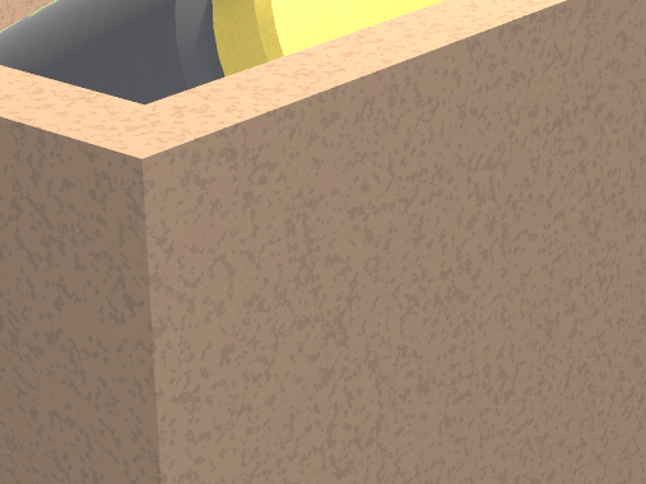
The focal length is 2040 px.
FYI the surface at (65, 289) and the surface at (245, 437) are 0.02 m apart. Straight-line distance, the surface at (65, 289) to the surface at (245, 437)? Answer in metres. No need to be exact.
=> 0.02 m
